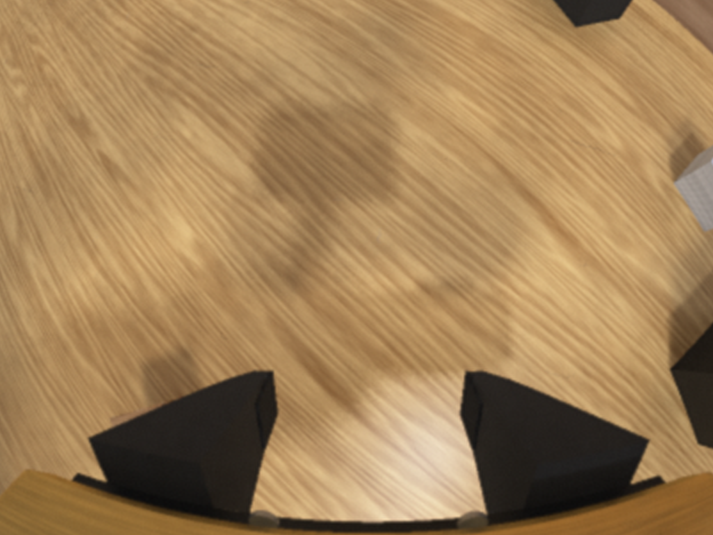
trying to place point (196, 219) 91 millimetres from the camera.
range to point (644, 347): 160 millimetres
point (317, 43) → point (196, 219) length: 117 millimetres
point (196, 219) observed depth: 185 millimetres
